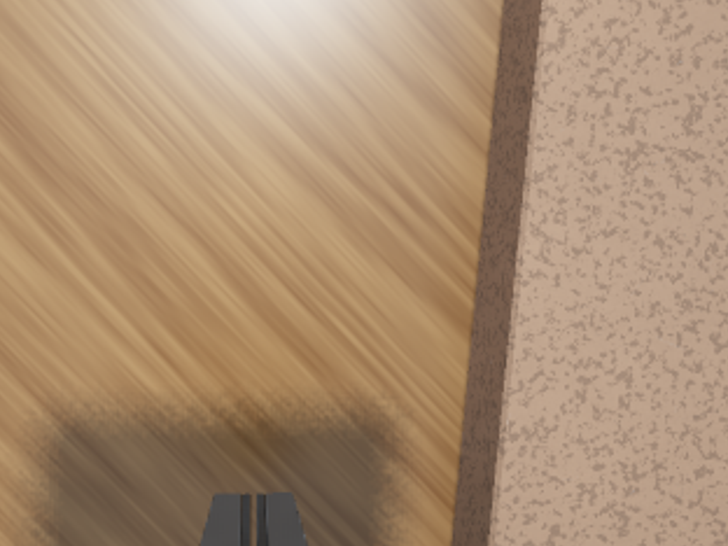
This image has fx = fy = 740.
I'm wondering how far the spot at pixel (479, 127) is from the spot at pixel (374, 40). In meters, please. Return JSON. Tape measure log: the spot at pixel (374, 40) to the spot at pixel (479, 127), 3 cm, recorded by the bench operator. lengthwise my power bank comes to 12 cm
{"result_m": 0.03}
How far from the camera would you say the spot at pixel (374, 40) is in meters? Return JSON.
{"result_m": 0.161}
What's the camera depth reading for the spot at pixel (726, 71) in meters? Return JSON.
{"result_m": 0.149}
